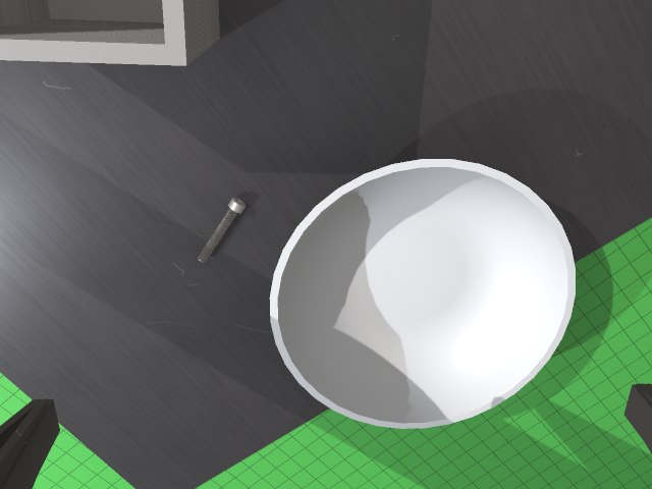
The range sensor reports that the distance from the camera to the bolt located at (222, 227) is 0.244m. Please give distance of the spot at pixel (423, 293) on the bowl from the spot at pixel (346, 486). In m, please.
0.12m
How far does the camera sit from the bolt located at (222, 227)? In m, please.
0.244m
